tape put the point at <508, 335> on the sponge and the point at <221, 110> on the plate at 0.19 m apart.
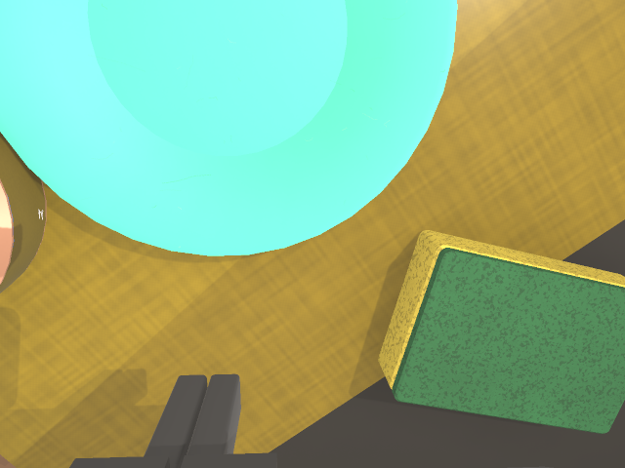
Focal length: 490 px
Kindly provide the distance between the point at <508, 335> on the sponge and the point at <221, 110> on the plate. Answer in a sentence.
It's 0.19 m.

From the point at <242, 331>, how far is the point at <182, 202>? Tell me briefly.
0.088 m

